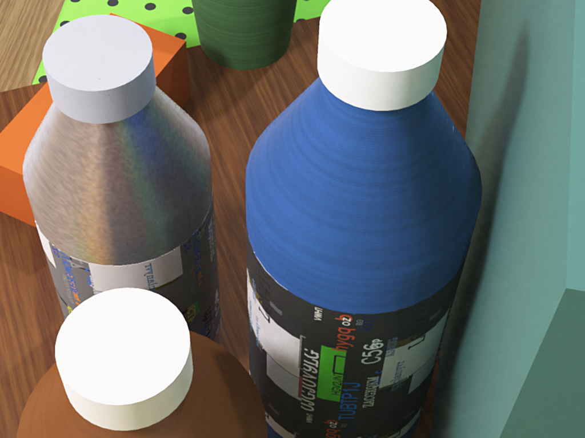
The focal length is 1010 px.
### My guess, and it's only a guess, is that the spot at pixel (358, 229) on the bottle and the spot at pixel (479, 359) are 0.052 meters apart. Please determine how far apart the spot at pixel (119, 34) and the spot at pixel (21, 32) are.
It comes to 1.382 meters.

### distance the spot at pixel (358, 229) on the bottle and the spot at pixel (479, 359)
Looks like 0.046 meters.

